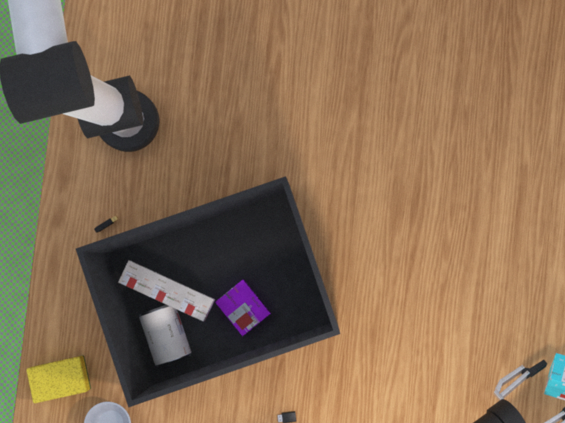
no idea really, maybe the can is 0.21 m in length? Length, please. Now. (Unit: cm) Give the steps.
Distance: about 189.4 cm
Endpoints: (156, 308), (174, 362)
Size in the image = sqrt((174 - 156)^2 + (362 - 308)^2) = 57 px
Focal length: about 980 px
True size = distance * size in the image / focal length = 189.4 * 57 / 980 = 11.0 cm
